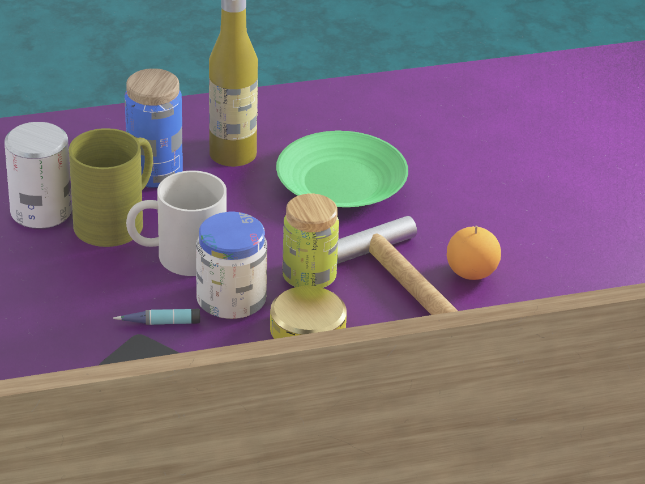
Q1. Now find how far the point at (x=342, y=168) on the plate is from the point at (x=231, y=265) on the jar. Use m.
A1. Roughly 0.34 meters.

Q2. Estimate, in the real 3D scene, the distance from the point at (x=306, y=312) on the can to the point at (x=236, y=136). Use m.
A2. About 0.34 meters apart.

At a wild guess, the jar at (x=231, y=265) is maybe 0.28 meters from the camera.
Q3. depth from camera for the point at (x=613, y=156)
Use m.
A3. I'd estimate 2.45 meters.

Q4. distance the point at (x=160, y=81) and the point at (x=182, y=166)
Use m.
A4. roughly 0.12 meters

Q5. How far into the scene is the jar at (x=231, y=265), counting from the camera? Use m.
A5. Its depth is about 2.11 meters.

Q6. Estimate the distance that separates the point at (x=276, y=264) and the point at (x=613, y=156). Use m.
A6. Roughly 0.49 meters.

